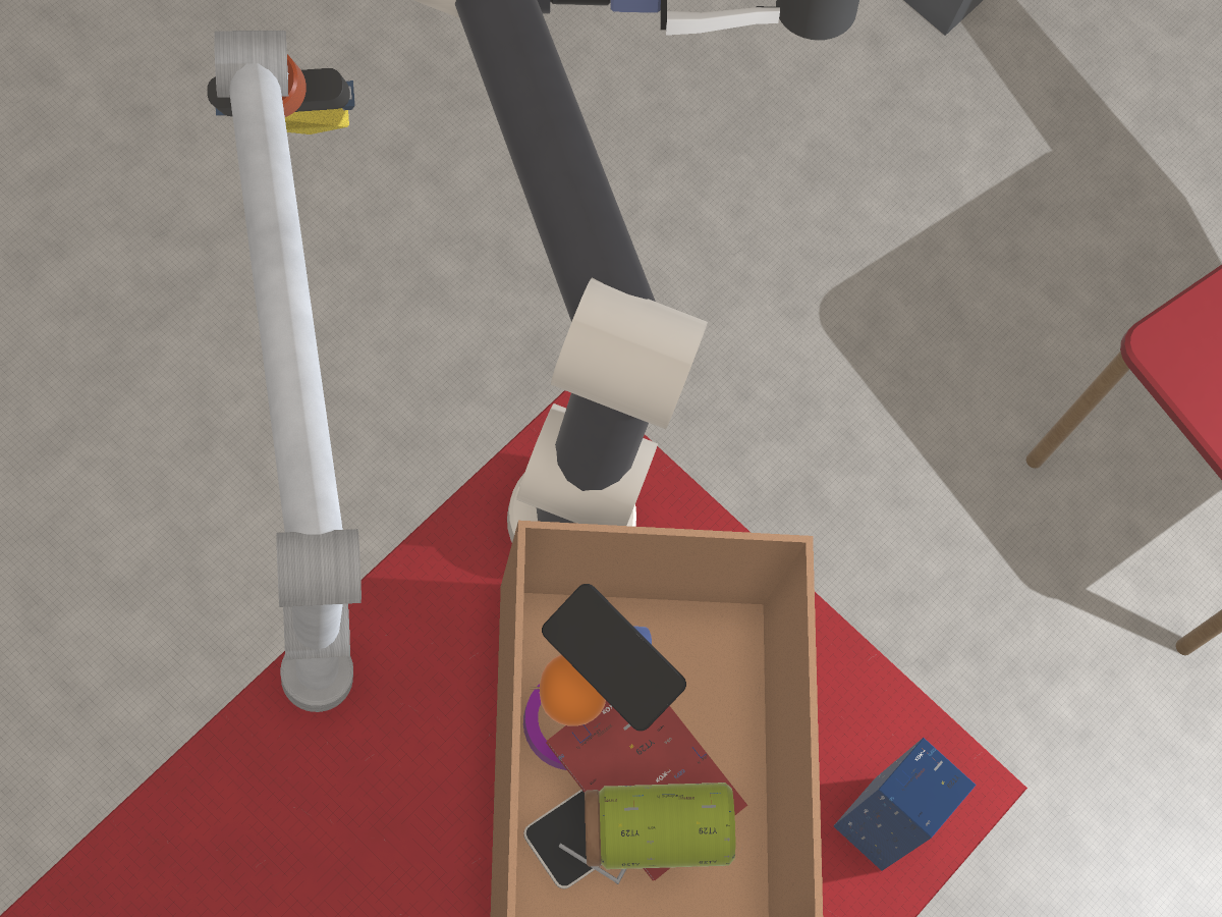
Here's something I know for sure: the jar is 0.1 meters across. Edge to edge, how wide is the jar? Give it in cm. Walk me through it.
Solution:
Real size = 10.0 cm (given)
There's nothing to calculate: the width is 10.0 cm.
